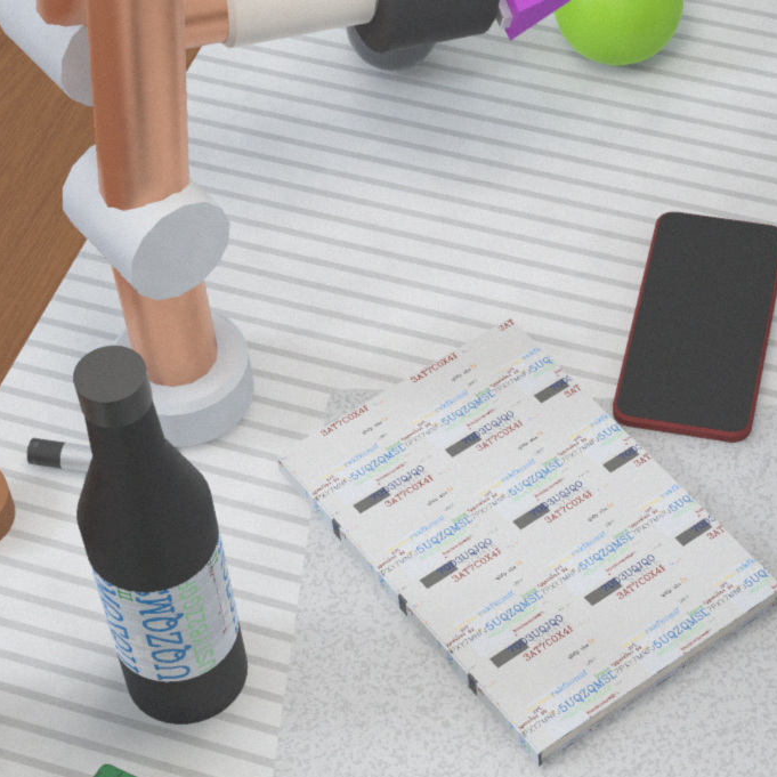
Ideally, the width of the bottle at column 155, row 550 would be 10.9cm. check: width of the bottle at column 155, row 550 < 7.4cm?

Yes.

